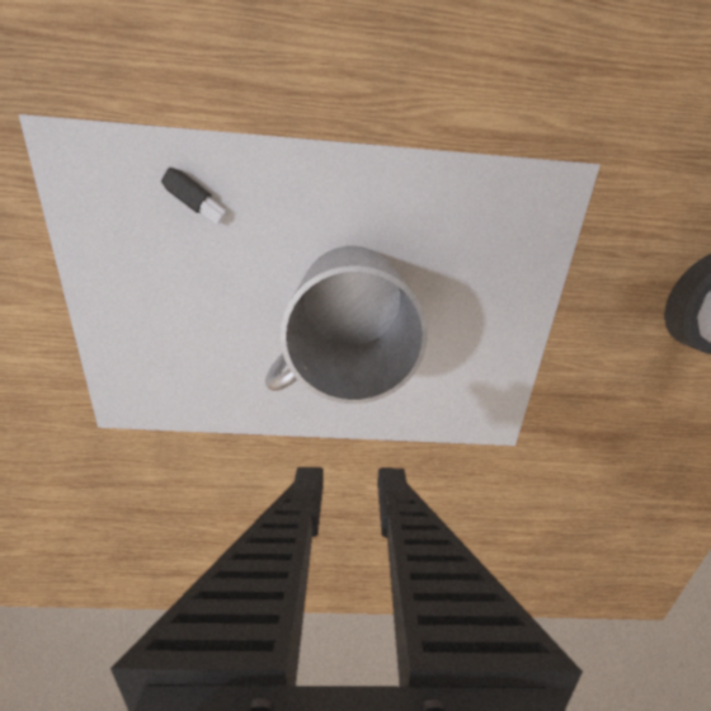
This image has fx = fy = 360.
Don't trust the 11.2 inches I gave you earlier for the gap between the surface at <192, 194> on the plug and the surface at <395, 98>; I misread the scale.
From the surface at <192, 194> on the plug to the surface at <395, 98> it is 6.3 inches.
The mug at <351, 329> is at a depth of 12.1 inches.
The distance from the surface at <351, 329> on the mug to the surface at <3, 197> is 11.1 inches.
